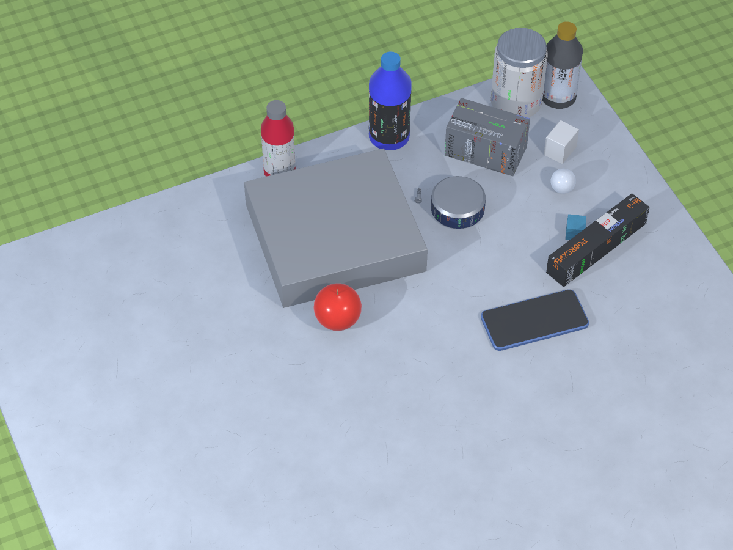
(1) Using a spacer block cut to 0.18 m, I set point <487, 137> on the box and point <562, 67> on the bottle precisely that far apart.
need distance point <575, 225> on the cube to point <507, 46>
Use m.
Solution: 0.32
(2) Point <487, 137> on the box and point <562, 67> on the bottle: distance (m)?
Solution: 0.18
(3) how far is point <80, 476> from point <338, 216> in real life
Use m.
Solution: 0.56
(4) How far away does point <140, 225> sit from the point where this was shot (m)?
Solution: 2.81
